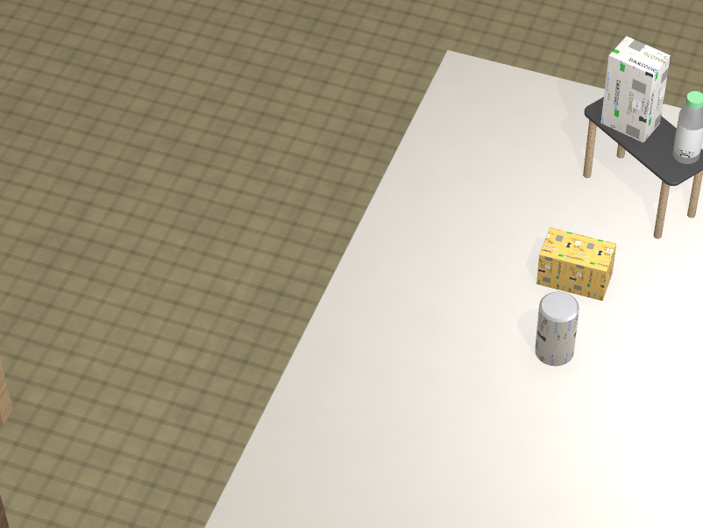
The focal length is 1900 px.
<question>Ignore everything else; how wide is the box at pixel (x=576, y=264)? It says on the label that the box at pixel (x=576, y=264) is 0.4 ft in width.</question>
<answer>0.4 ft</answer>
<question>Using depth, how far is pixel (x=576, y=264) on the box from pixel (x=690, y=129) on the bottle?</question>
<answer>0.9 ft</answer>
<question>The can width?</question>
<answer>0.2 ft</answer>
